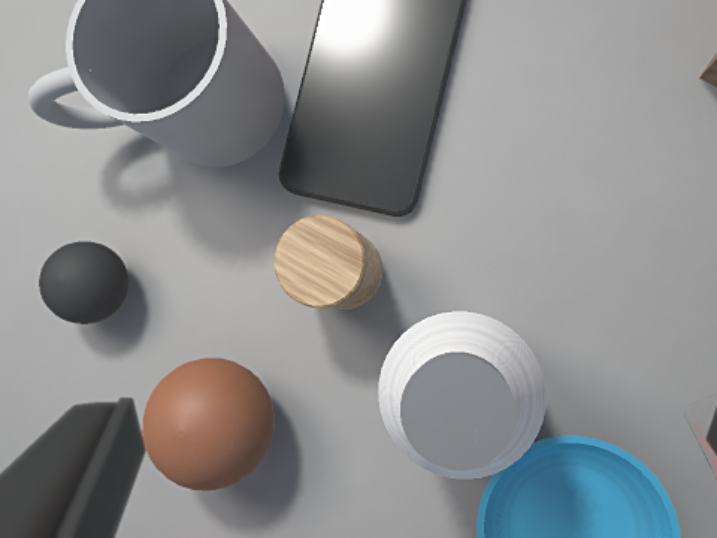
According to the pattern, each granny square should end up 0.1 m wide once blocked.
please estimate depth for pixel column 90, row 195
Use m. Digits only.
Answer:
0.333
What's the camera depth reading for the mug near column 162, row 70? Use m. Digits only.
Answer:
0.322
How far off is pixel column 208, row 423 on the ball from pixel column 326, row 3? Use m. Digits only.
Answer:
0.202
